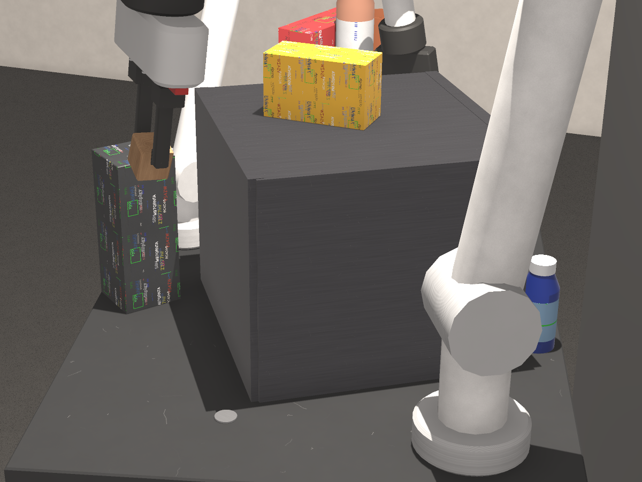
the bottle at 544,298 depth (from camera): 1409 millimeters
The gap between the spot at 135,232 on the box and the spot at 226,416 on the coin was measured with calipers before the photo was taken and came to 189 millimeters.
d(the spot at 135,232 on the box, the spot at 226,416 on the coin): 189 millimeters
